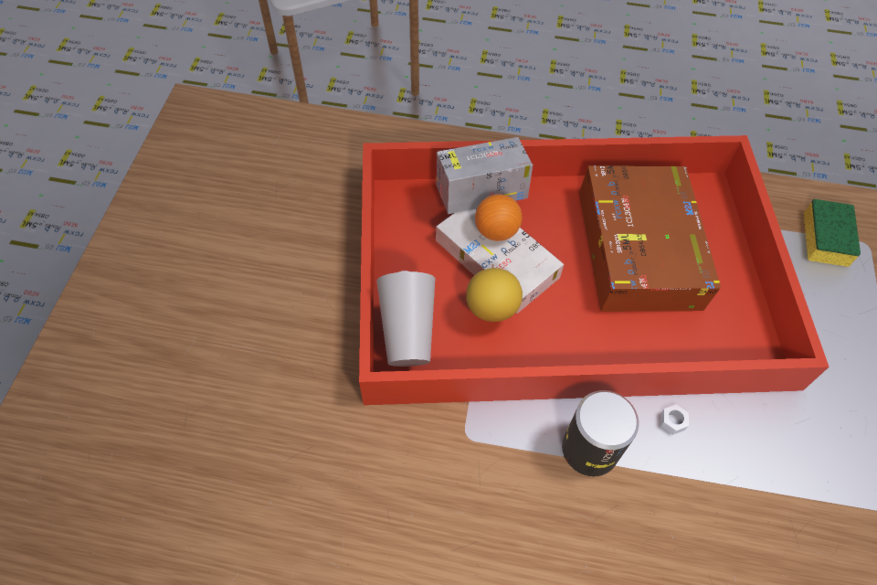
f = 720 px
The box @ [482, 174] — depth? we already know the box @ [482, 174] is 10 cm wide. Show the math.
Physical size ≈ 10.0 cm, as given
Edges: (479, 144), (488, 196)
Apparent size = √((488 − 479)² + (196 − 144)²) = 53 px
Distance = focal length × physical size ÷ apparent size = 720 × 10.0 ÷ 53 = 135.8 cm
